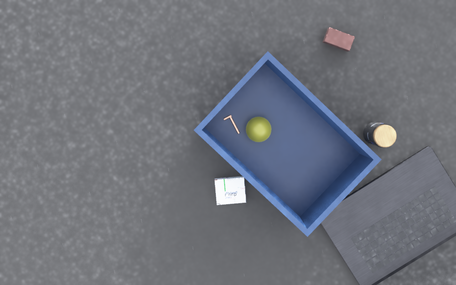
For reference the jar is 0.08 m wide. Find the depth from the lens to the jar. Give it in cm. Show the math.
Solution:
Real size = 8.0 cm (your figure)
Edge pixels: (376, 146), (382, 123)
Apparent size = sqrt((382 - 376)^2 + (146 - 123)^2) = 24 px
Focal length: about 680 px
Depth = focal length * real size / apparent size = 680 * 8.0 / 24 = 226.7 cm
